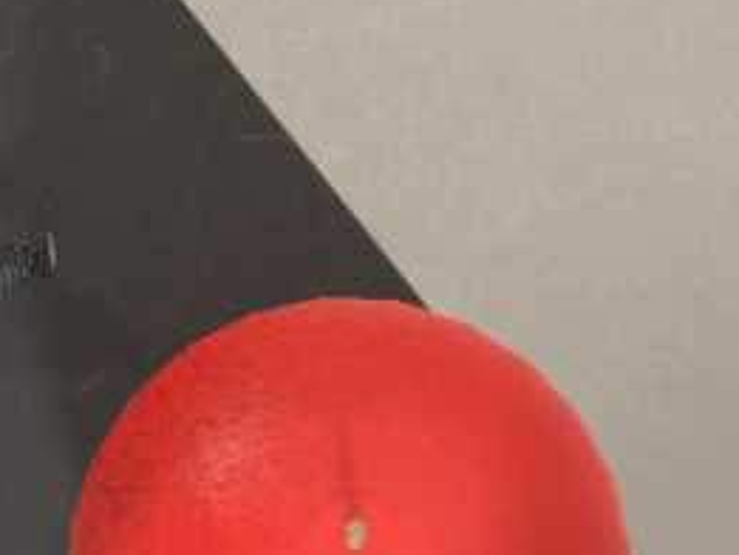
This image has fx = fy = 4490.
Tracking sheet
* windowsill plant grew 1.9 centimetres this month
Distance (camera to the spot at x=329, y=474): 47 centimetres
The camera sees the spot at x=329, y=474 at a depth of 47 centimetres.
